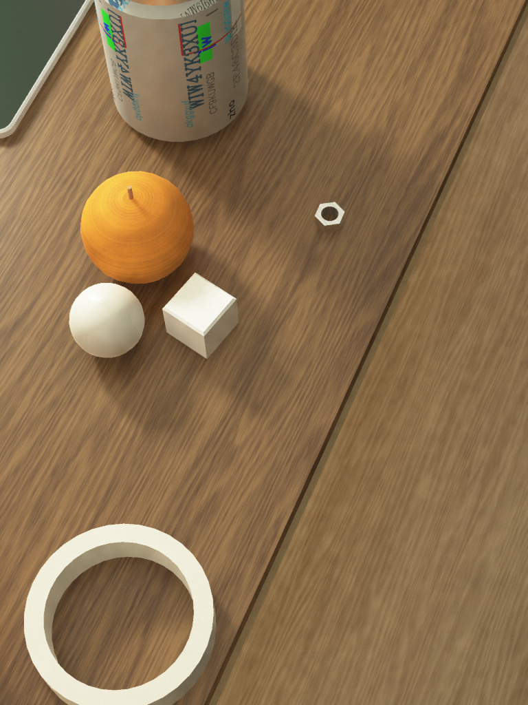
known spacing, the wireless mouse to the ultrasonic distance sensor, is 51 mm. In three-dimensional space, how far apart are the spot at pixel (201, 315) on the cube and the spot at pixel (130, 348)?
45 mm
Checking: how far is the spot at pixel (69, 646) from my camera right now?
637 mm
